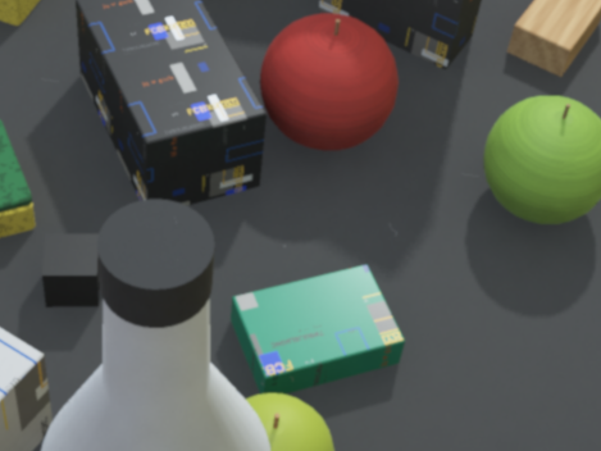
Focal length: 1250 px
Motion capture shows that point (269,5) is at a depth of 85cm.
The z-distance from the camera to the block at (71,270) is 66cm.
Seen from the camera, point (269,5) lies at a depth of 85cm.
